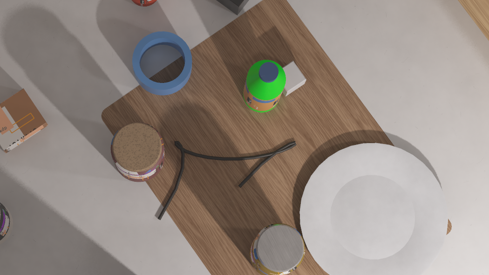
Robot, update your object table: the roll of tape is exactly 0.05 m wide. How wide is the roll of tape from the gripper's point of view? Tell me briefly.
I'll go with the given 0.05 m.

